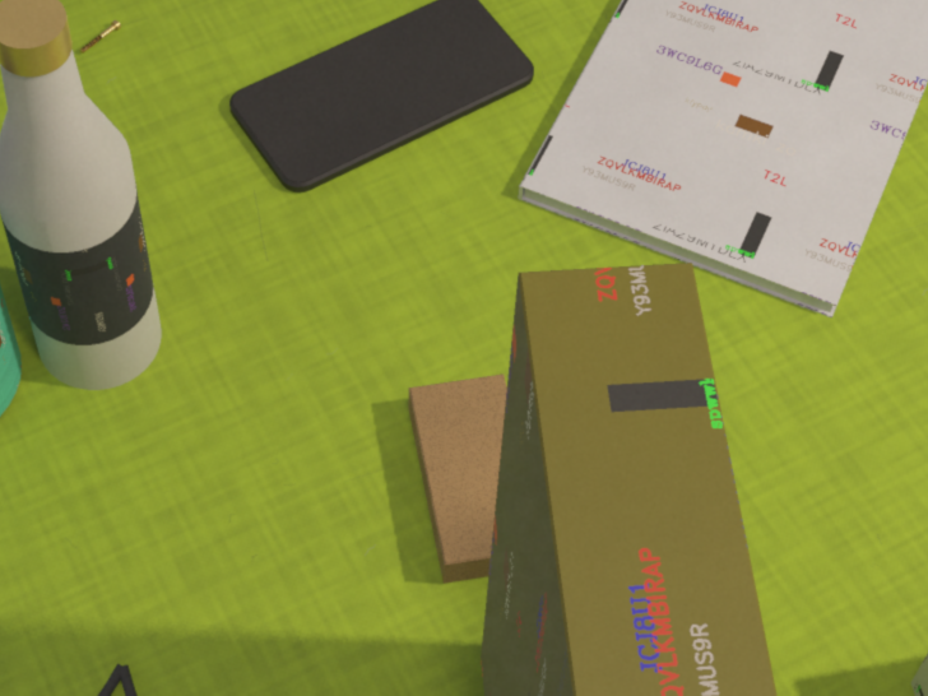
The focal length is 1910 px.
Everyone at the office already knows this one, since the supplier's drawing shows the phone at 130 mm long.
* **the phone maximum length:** 130 mm.
